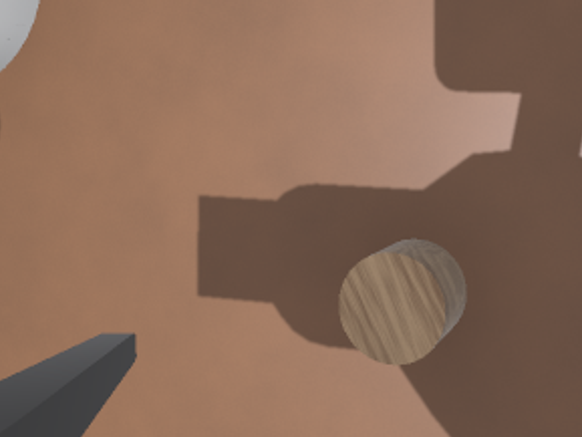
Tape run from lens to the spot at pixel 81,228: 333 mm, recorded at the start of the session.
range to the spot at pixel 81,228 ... 333 mm
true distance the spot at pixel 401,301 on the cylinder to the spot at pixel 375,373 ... 48 mm
